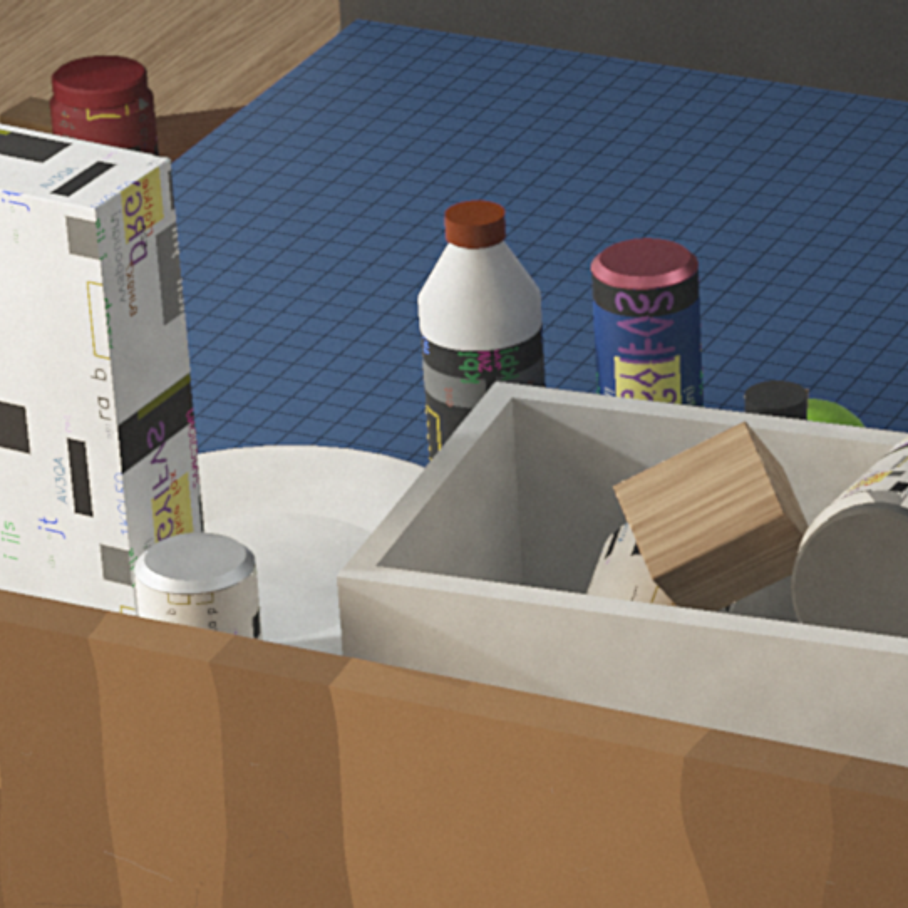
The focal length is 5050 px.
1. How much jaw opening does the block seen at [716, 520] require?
0.07 meters
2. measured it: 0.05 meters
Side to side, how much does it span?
0.05 meters
